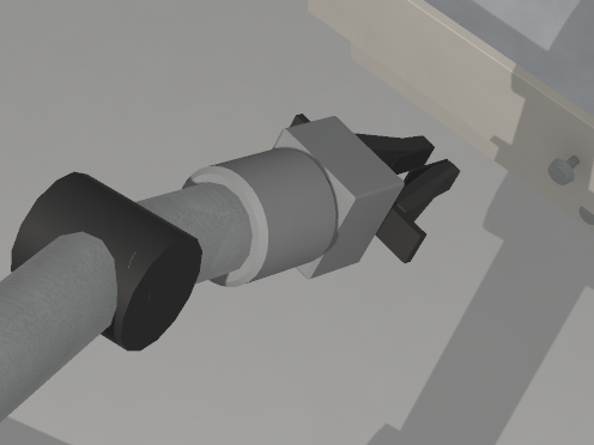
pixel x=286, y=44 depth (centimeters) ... 244.5
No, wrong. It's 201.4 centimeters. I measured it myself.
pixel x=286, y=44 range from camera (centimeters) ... 201.4
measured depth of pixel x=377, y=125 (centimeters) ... 194.8
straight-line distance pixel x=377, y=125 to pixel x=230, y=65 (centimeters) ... 17
